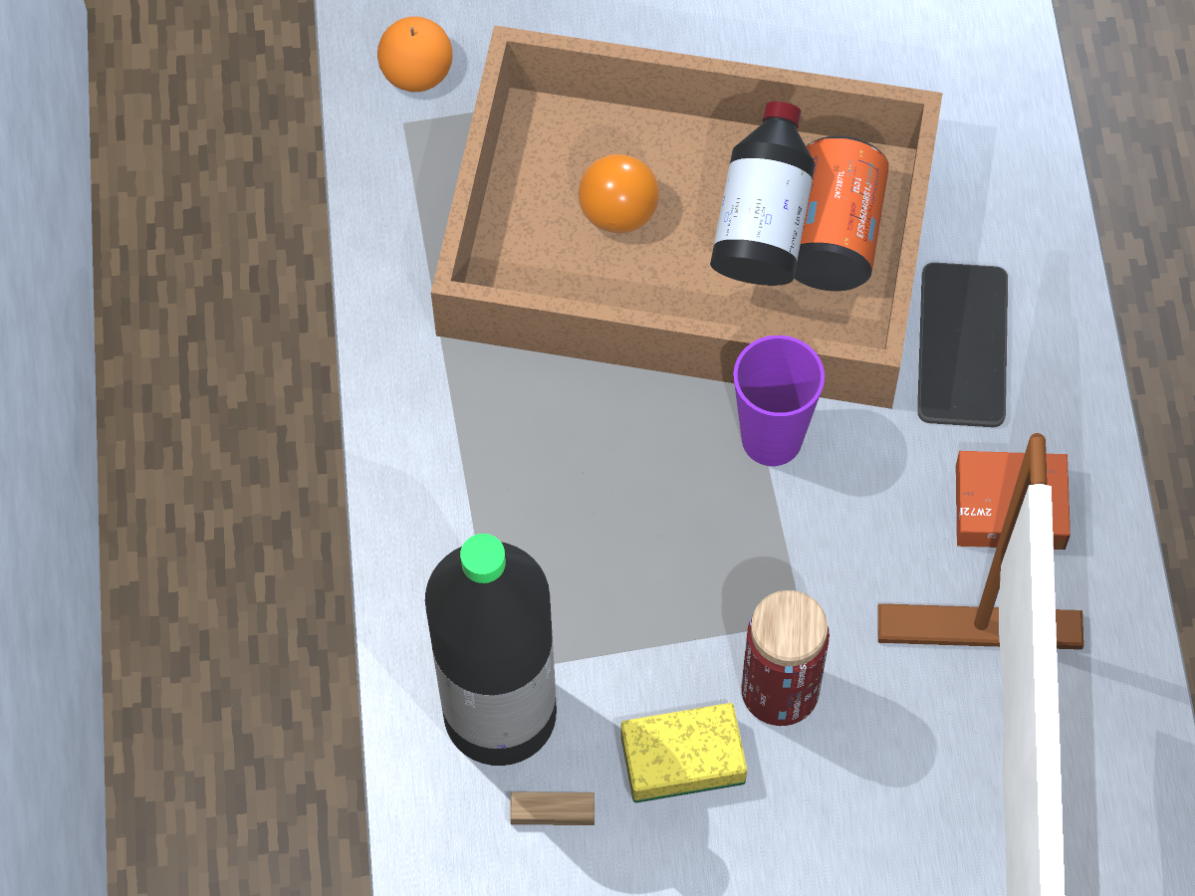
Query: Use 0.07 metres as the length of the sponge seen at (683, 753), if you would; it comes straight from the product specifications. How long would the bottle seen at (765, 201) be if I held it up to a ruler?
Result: Approximately 0.12 metres.
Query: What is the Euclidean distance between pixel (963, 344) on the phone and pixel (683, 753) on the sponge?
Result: Approximately 0.34 metres.
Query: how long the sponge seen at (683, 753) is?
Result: 0.07 metres.
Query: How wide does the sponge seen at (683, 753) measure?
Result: Approximately 0.05 metres.
